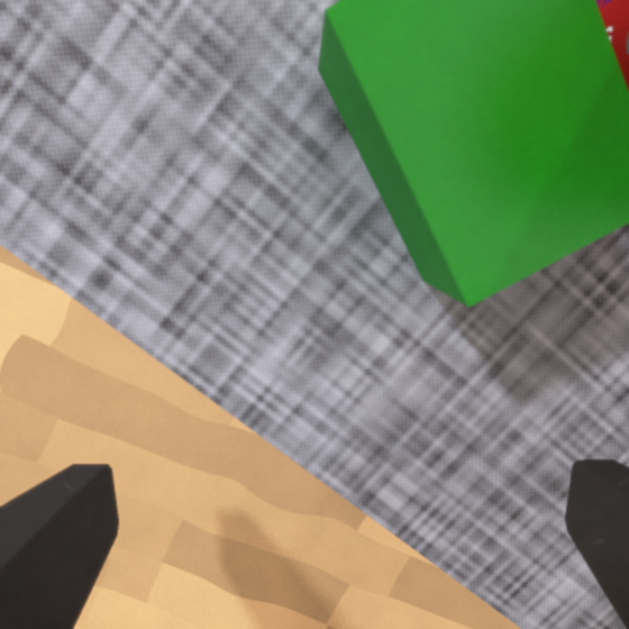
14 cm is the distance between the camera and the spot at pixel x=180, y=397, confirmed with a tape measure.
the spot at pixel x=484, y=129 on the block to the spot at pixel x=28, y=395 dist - 14 cm
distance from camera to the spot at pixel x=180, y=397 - 14 cm
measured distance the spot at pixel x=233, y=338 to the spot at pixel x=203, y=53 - 8 cm
